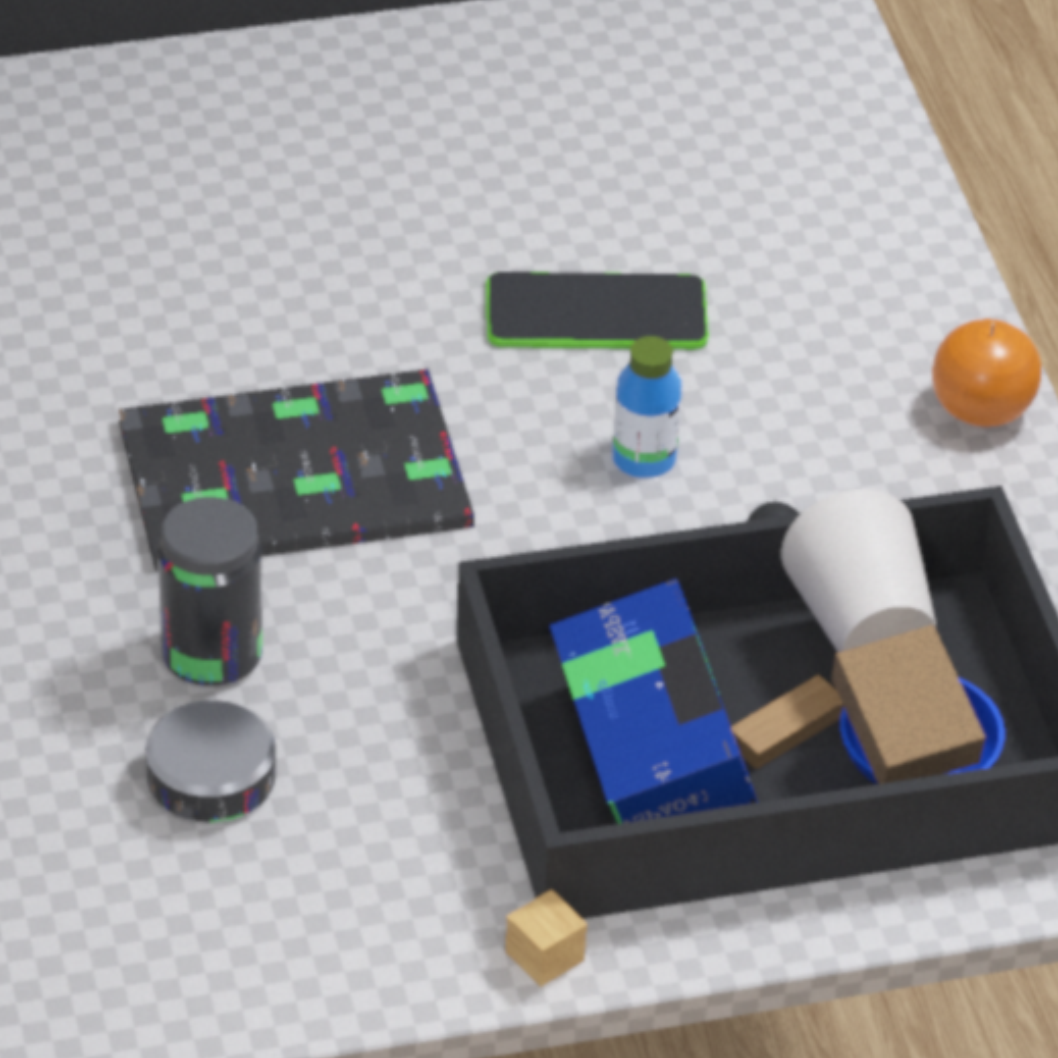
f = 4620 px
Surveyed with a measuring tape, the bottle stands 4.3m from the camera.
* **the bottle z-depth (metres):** 4.3
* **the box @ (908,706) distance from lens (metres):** 4.01
